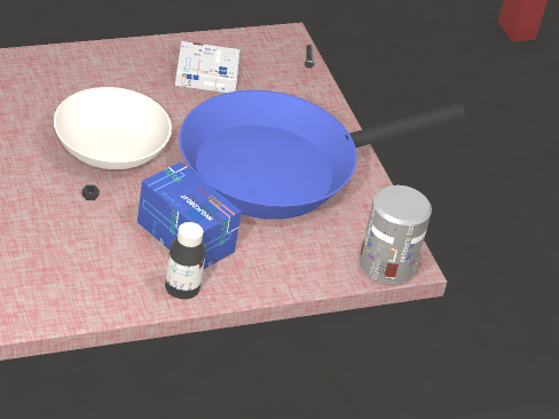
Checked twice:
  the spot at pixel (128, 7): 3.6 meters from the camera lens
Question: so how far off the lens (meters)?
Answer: 3.6 meters

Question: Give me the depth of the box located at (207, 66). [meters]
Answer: 2.4 meters

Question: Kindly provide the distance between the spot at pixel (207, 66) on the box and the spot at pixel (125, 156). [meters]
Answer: 0.22 meters

